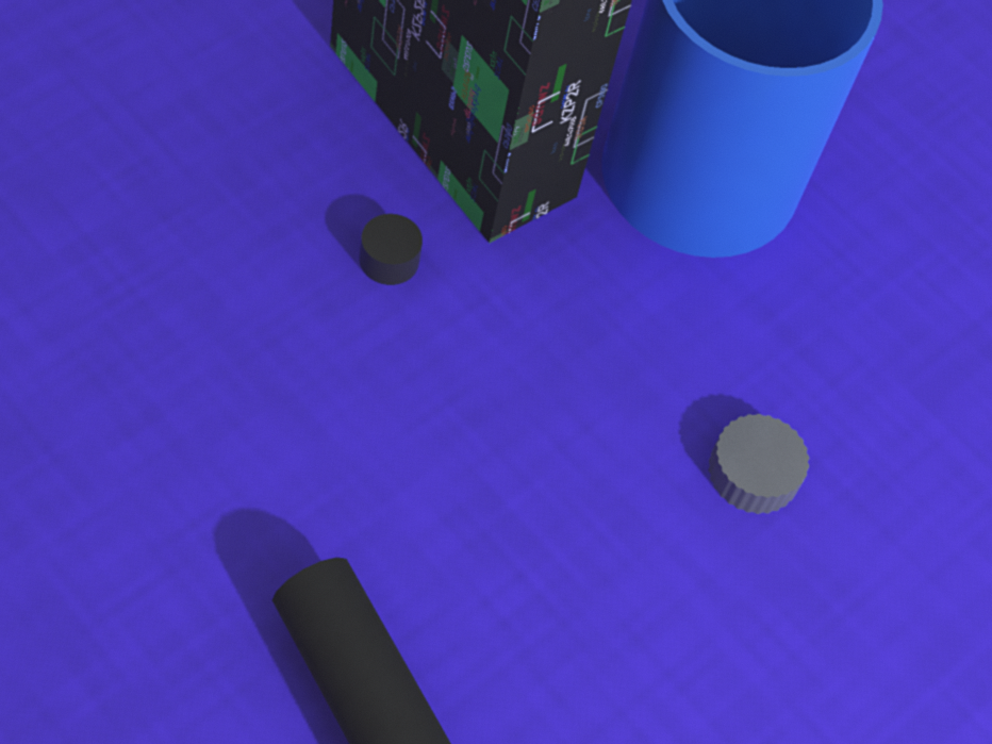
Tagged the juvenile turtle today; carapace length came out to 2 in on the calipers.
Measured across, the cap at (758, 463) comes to 1 in.
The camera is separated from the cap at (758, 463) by 22 in.
